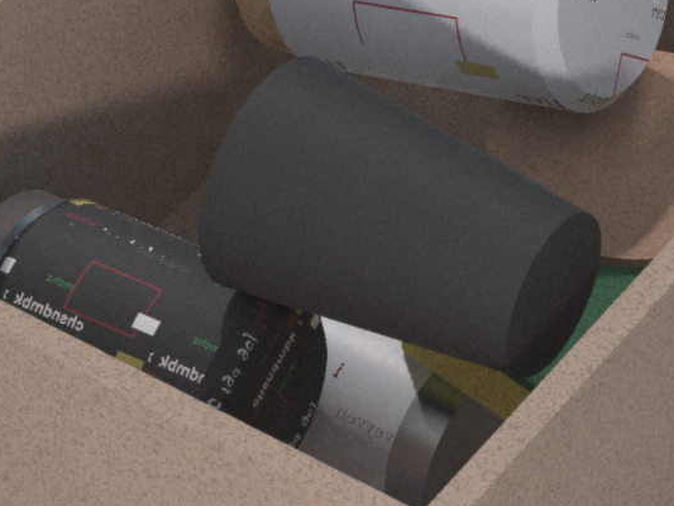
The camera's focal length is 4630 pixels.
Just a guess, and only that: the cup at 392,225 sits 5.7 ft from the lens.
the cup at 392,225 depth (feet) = 4.7
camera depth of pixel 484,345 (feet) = 4.7
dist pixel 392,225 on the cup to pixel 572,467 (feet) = 0.3
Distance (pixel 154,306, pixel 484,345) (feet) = 0.4
